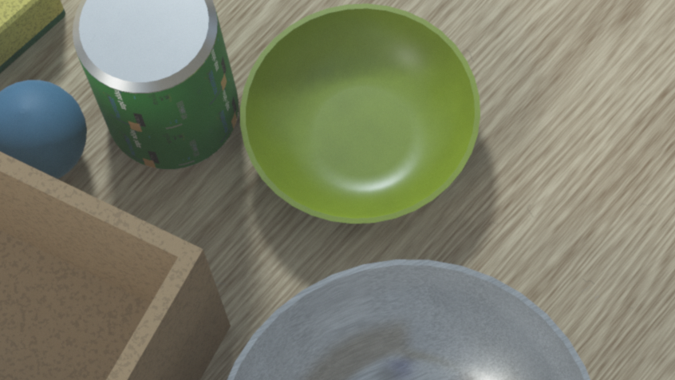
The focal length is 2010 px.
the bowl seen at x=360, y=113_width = 13 cm
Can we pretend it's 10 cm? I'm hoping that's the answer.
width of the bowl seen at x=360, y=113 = 13 cm
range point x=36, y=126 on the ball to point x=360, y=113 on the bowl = 18 cm
